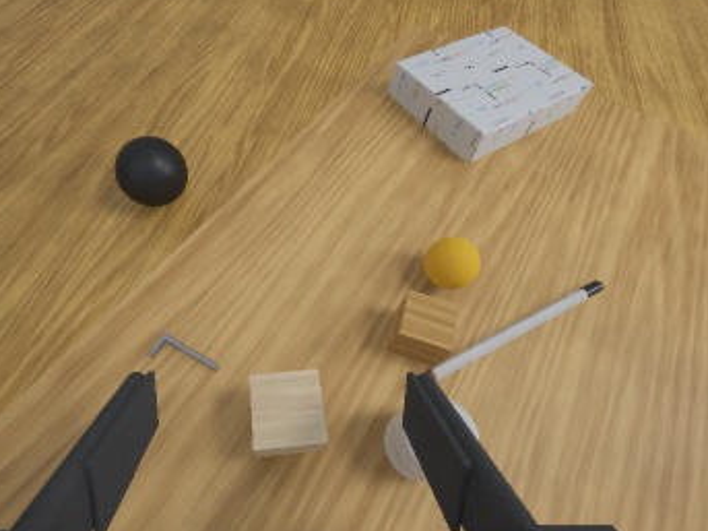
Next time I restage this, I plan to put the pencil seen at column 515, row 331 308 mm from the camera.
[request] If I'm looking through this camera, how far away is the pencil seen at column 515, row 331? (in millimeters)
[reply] 228 mm.
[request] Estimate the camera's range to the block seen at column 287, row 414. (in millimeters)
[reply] 158 mm.
